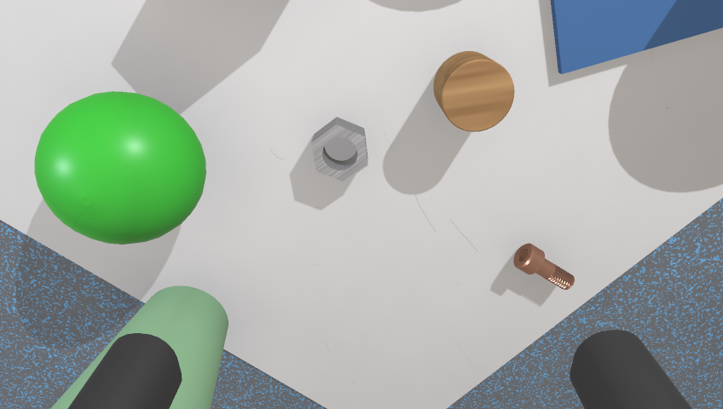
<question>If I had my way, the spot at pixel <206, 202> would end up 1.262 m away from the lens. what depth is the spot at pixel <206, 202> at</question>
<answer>Somewhere near 0.248 m.</answer>
